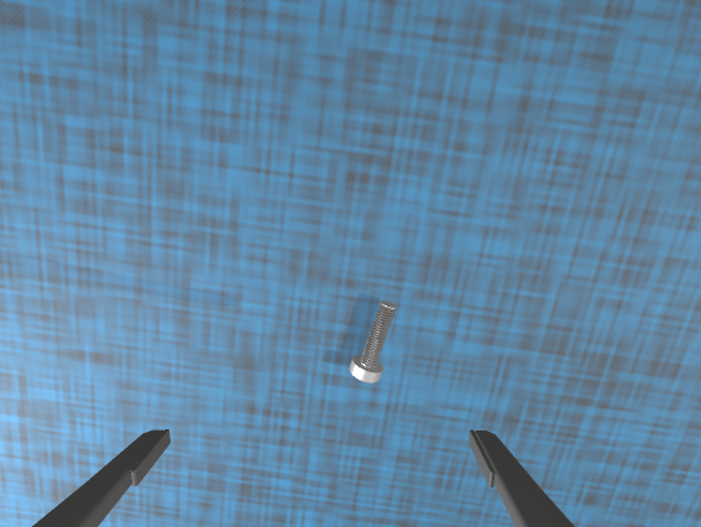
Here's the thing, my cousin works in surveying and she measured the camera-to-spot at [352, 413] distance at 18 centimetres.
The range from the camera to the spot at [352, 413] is 18 centimetres.
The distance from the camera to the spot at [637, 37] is 14.1 centimetres.
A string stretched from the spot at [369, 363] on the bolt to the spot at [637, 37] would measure 18.2 centimetres.
